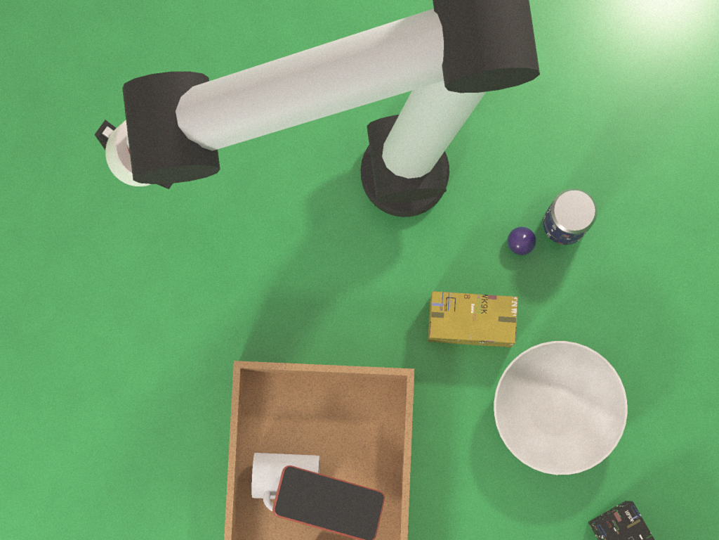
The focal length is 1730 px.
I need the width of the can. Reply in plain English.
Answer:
It's about 0.2 feet across.
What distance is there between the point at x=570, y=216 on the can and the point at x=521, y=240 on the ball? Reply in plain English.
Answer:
Around 0.3 feet.
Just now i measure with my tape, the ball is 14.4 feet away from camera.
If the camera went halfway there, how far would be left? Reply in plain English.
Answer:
Going by the figure you gave, it's 7.2 feet.
